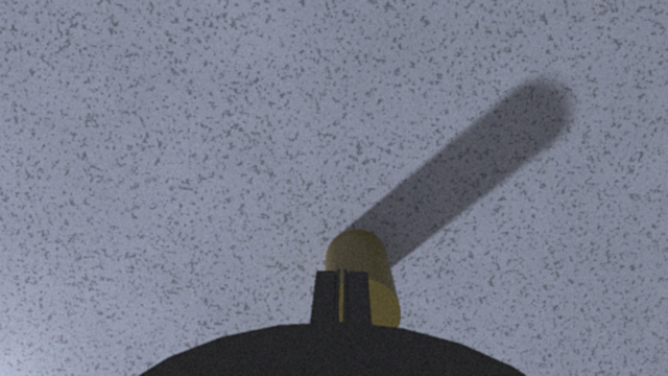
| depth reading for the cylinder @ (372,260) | 0.2 m |
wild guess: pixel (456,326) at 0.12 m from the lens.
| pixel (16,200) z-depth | 0.23 m |
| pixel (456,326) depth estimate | 0.25 m |
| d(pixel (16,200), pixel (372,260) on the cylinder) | 0.16 m |
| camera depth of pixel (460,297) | 0.24 m |
